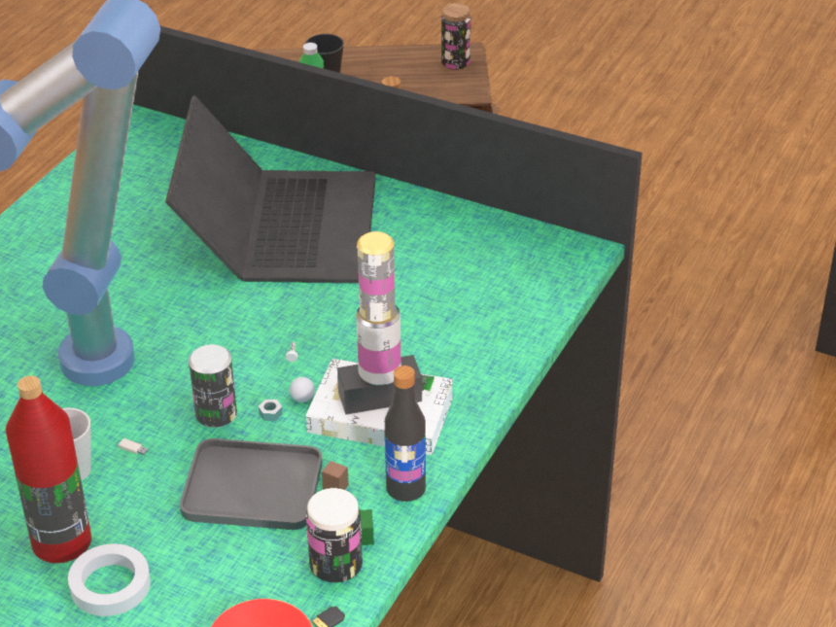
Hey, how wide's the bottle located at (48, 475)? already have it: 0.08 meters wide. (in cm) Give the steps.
Real size = 8.0 cm, as given
No estimate is needed, so the answer is 8.0 cm.
